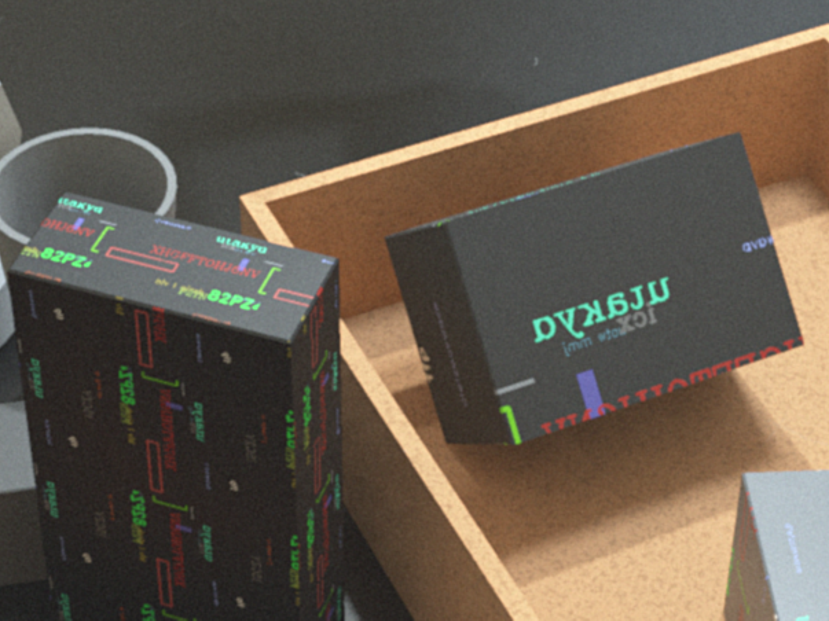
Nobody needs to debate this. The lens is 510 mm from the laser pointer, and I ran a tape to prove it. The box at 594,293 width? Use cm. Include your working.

Depth ≈ 83.2 cm
Edges: (561, 182), (628, 404)
Apparent size = √((628 − 561)² + (404 − 182)²) = 232 px
Focal length ≈ 2370 px
Actual size = depth × apparent size ÷ focal length = 83.2 × 232 ÷ 2370 = 8.1 cm
